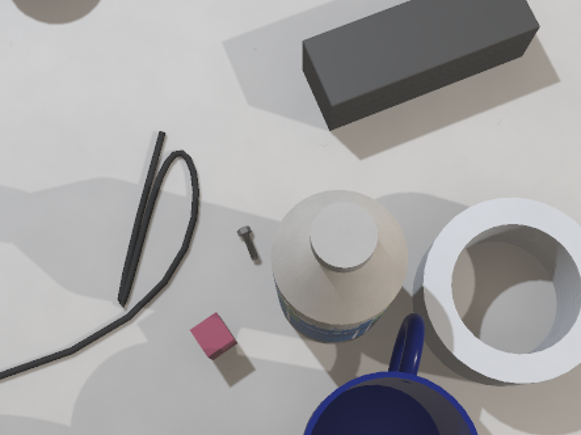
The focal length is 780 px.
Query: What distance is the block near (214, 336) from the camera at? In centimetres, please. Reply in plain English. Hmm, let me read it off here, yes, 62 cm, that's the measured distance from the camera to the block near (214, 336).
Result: I'll go with the given 62 cm.
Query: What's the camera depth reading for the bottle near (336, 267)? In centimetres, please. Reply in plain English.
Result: It's 46 cm away.
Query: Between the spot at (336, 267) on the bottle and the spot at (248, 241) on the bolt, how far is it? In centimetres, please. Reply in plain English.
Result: It comes to 22 cm.
